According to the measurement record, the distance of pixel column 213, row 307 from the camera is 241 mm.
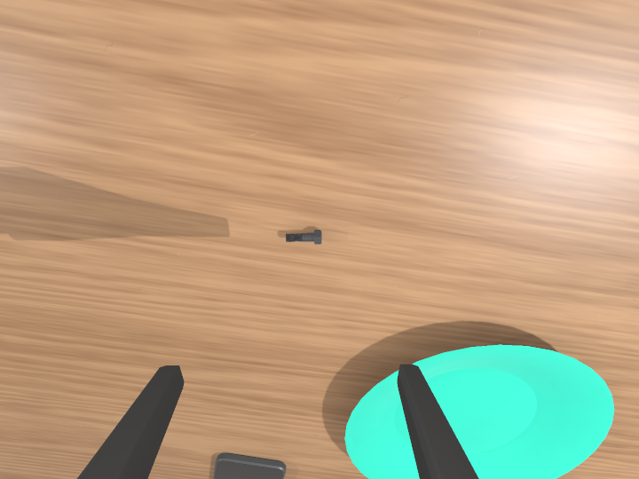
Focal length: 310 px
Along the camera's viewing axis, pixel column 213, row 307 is 241 mm out.
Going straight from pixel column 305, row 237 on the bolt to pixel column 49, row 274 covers 194 mm.
